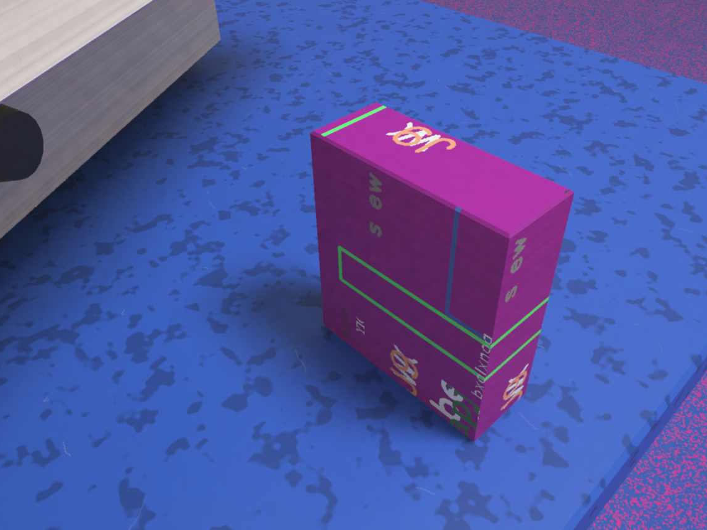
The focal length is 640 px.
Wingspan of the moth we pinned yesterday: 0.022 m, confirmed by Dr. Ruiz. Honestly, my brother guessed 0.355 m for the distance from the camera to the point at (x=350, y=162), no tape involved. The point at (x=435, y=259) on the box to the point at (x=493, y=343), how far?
I'd say 0.027 m.
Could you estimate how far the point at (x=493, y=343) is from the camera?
About 0.169 m.
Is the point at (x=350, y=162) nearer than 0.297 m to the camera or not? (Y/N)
Y
